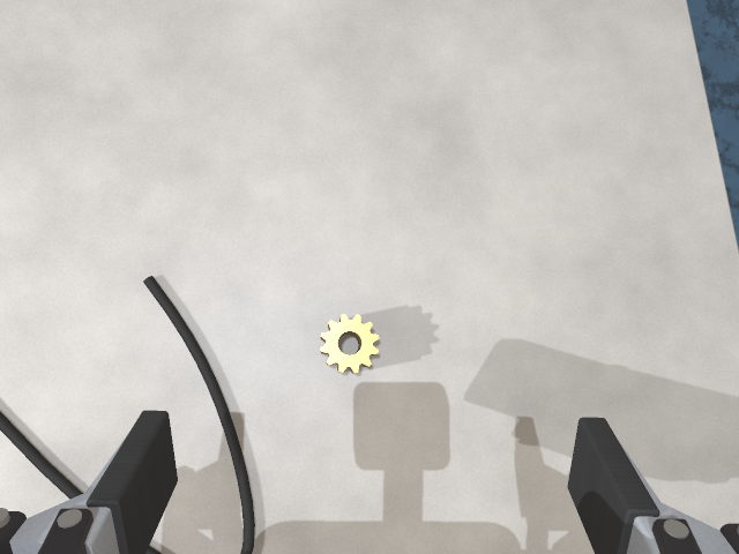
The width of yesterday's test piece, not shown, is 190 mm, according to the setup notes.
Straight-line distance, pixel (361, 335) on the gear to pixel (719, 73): 1061 mm.
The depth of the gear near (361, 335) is 240 mm.
